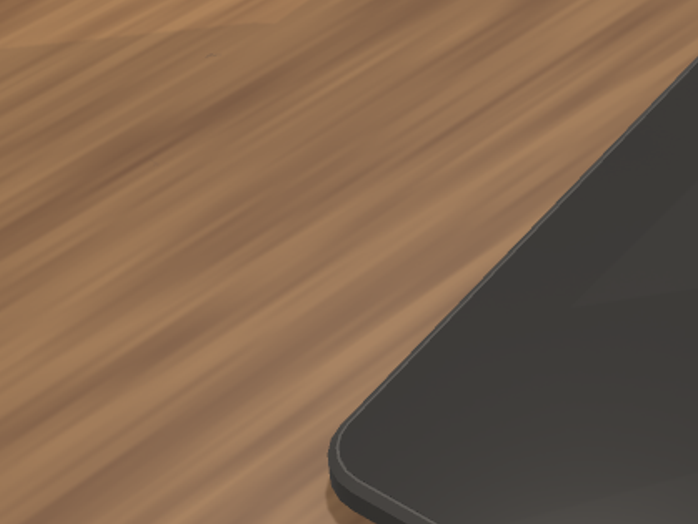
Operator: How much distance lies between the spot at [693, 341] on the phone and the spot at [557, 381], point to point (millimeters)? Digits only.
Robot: 27
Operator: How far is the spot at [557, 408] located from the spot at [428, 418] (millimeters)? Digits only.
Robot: 23
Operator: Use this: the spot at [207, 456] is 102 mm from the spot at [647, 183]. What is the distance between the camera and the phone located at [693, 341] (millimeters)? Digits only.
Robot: 345
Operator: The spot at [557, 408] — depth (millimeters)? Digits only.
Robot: 336
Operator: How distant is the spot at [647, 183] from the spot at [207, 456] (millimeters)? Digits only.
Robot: 102
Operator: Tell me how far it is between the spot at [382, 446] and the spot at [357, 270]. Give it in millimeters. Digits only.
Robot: 52
